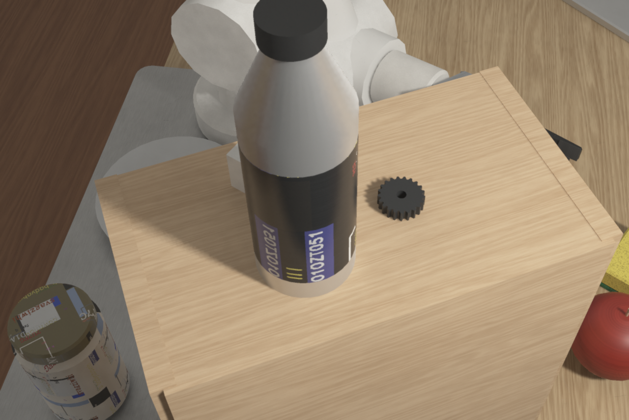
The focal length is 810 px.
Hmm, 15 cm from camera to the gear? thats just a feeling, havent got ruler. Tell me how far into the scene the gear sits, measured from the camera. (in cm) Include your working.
Physical size ≈ 2.8 cm
Endpoints: (377, 198), (424, 198)
Size in the image = 424 − 377 = 47 px
Depth = focal length × physical size ÷ size in the image = 810 × 2.8 ÷ 47 = 48.3 cm
